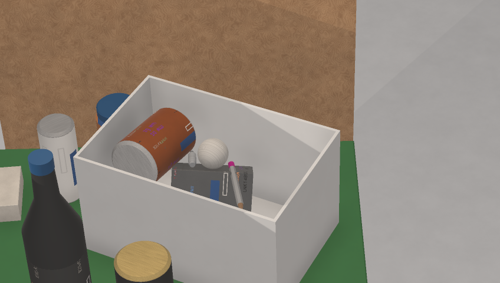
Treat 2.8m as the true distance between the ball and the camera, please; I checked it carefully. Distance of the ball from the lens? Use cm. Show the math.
Distance ~ 280.0 cm (your figure)
No estimate is needed, so the answer is 280.0 cm.
